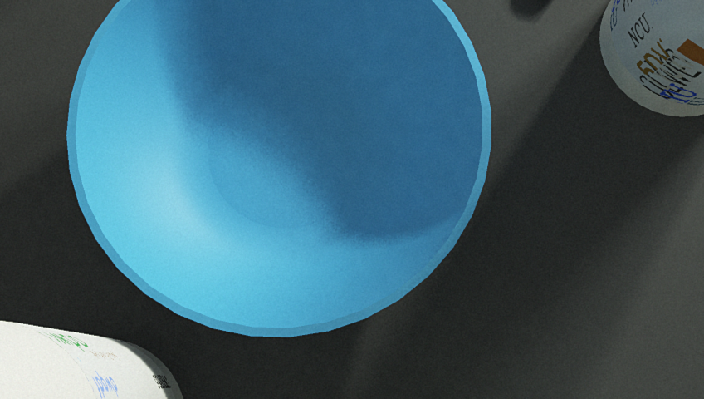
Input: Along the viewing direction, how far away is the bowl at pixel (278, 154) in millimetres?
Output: It's 333 mm away.
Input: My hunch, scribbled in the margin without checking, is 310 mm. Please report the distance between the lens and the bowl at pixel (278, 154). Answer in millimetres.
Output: Approximately 333 mm.
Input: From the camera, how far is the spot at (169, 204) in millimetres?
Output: Roughly 321 mm from the viewpoint.
